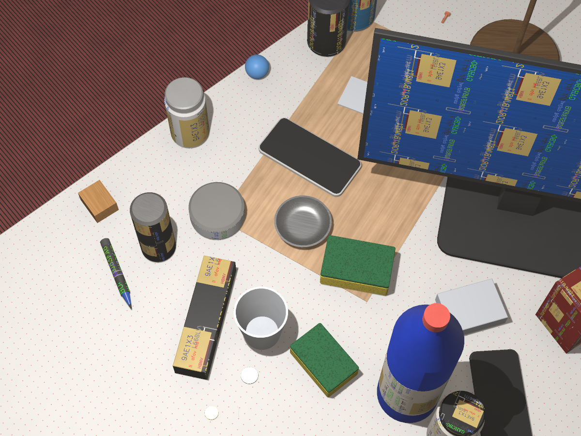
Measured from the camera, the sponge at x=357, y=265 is 1.49 metres away.
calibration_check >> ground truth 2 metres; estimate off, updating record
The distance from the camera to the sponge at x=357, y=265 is 2 metres.
